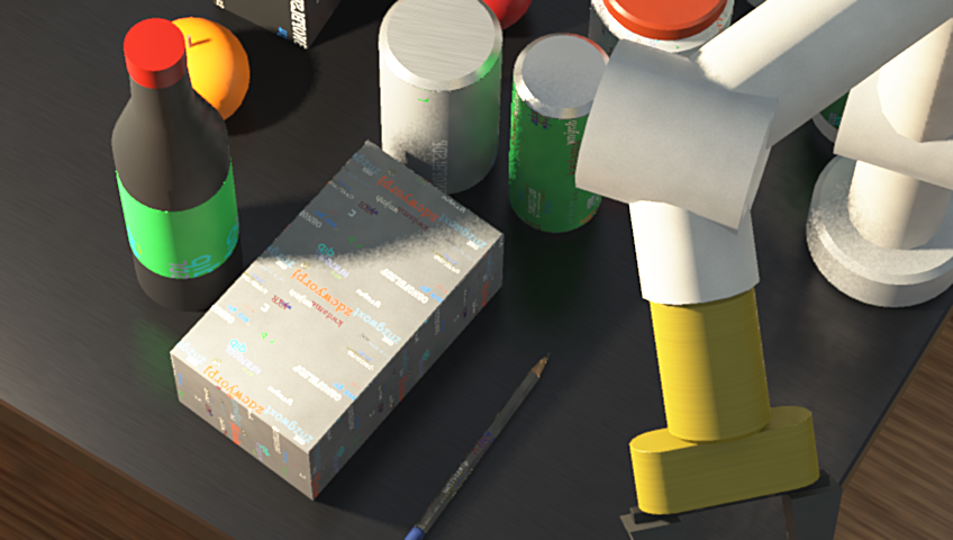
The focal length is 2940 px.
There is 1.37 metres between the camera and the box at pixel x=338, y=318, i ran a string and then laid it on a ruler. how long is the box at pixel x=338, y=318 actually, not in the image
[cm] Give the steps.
Distance ≈ 137.0 cm (your figure)
Edge pixels: (230, 438), (445, 194)
Size in pixels = √((445 − 230)² + (438 − 194)²) = 325 px
Actual size = distance × size in pixels / focal length = 137.0 × 325 / 2940 = 15.1 cm
